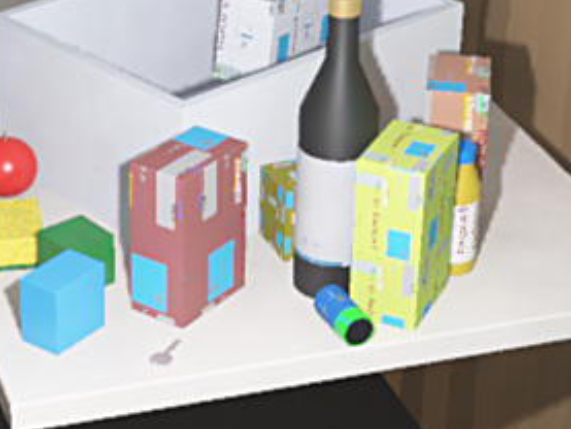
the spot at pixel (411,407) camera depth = 3 metres.
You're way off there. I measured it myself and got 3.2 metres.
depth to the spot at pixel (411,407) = 3.2 metres.
